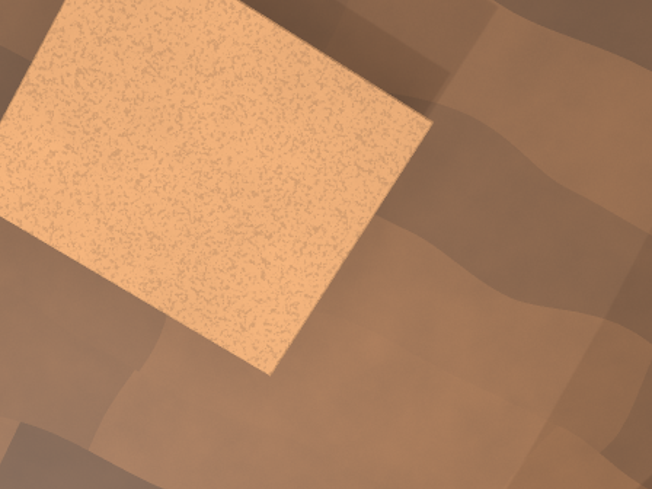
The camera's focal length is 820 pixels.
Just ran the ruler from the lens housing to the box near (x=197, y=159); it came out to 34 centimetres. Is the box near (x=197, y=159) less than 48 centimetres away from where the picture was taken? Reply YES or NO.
YES

